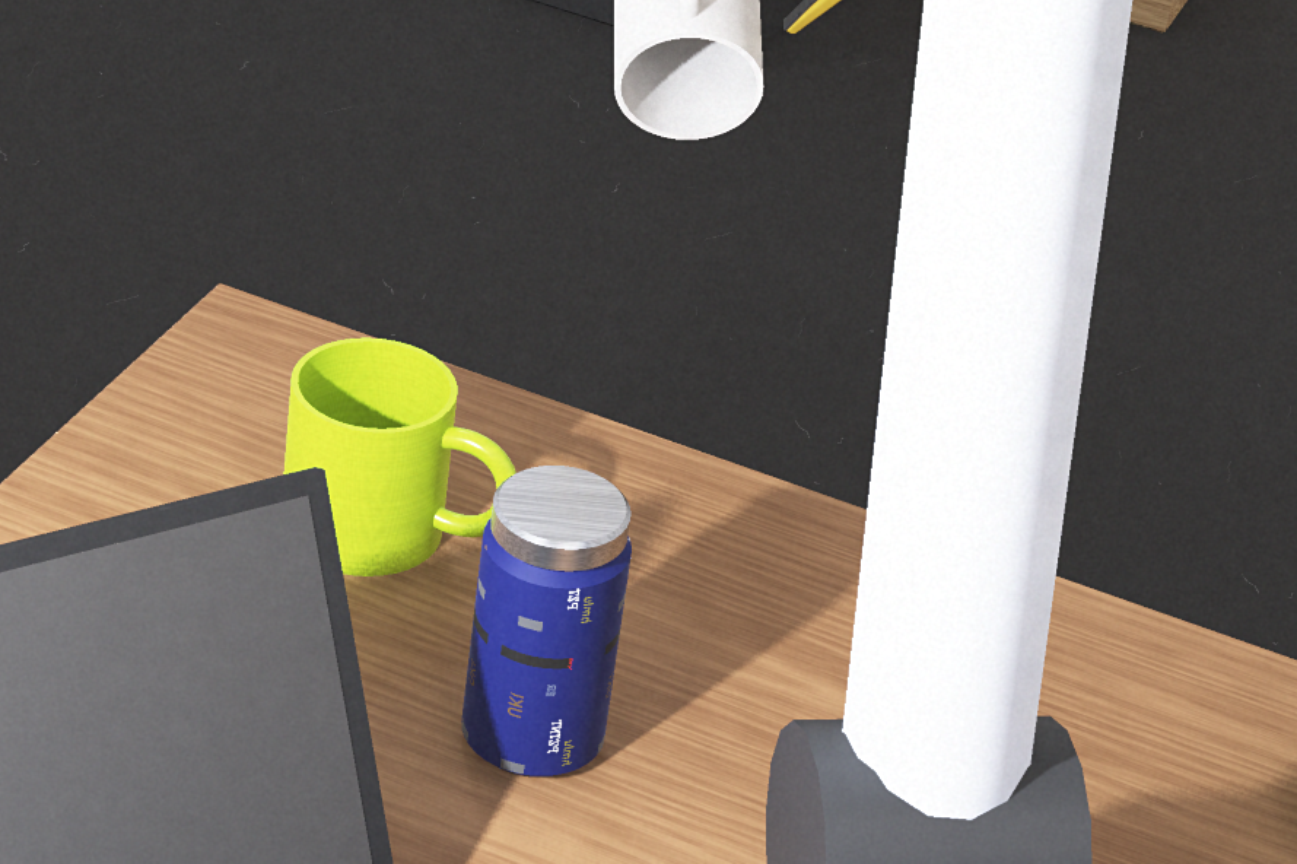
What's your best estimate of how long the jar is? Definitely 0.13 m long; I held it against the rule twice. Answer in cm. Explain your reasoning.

Real span ~ 13.0 cm, as given
So the length is 13.0 cm.
